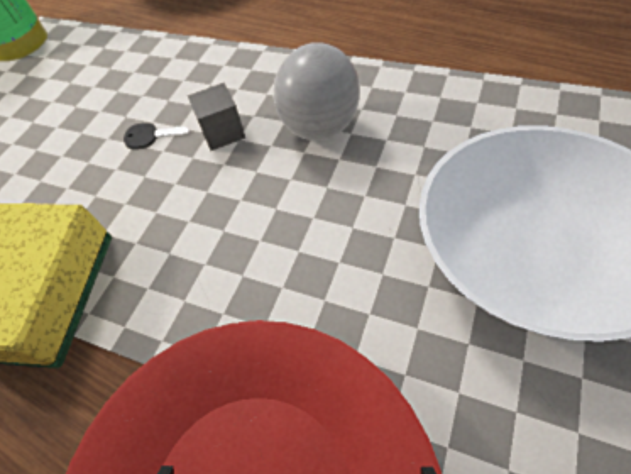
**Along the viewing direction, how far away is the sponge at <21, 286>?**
The z-distance from the camera to the sponge at <21, 286> is 7.4 in.

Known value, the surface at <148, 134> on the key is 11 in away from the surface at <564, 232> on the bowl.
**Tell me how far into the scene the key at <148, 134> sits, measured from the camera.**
The key at <148, 134> is at a depth of 11.4 in.

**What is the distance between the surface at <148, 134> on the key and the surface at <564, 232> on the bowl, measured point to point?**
The distance from the surface at <148, 134> on the key to the surface at <564, 232> on the bowl is 11 in.

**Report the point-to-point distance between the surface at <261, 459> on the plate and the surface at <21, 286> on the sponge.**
Between the surface at <261, 459> on the plate and the surface at <21, 286> on the sponge, the distance is 5.8 in.

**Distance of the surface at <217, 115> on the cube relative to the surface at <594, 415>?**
The direct distance between the surface at <217, 115> on the cube and the surface at <594, 415> works out to 10.4 in.

